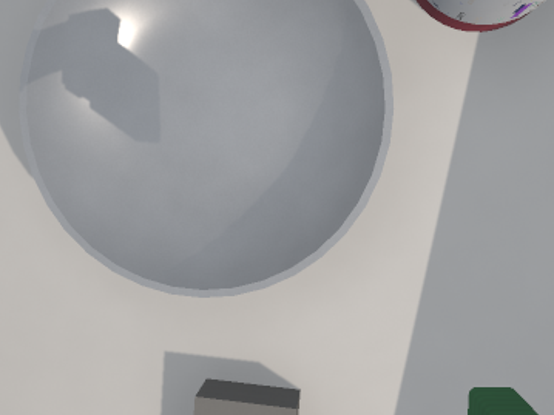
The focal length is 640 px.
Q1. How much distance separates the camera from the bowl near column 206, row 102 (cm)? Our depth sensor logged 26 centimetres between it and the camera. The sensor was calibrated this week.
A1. 26 centimetres

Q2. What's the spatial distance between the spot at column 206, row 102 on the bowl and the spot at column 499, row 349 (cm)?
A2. 15.6 centimetres

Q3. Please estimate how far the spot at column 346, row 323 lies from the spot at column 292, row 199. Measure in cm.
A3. 5.7 centimetres

